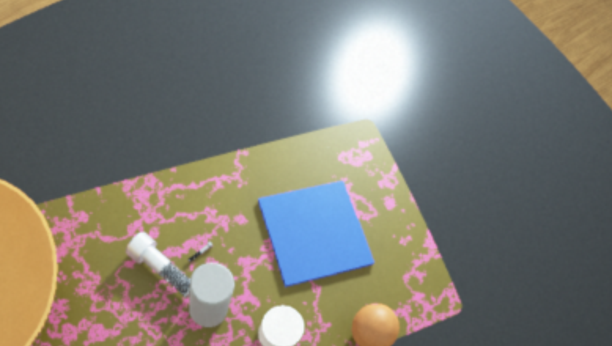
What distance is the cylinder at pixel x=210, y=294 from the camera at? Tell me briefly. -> Maybe 39.6 centimetres.
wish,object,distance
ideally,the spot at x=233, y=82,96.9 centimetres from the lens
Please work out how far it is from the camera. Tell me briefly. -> Roughly 59 centimetres from the viewpoint.
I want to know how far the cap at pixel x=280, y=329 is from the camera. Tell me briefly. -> Close to 43.9 centimetres.
